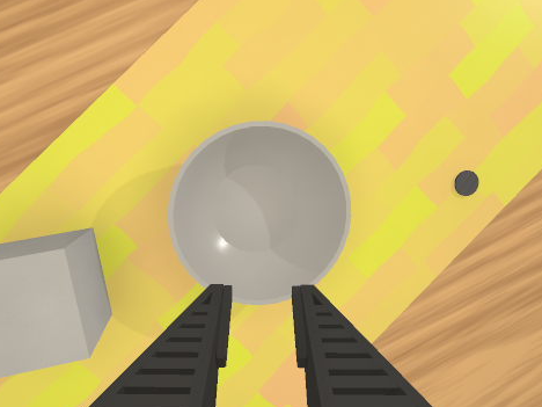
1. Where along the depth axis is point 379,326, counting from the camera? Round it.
29 centimeters
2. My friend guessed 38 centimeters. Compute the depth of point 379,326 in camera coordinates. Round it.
29 centimeters
